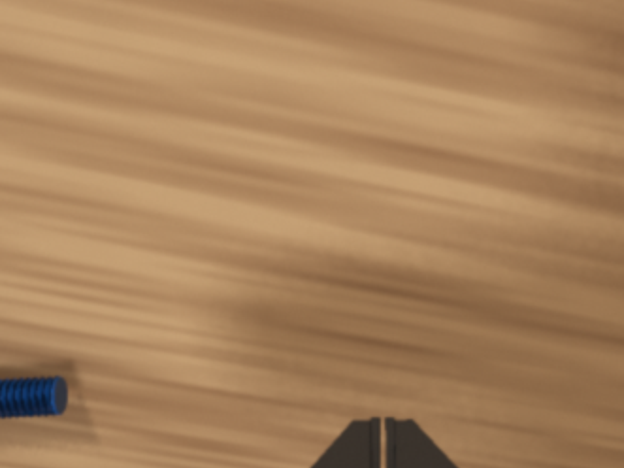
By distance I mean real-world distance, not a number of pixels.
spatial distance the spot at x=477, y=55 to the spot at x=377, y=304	54 millimeters
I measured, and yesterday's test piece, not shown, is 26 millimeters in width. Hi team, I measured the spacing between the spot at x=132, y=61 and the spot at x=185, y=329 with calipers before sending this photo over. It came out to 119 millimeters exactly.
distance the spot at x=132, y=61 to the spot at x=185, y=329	119 millimeters
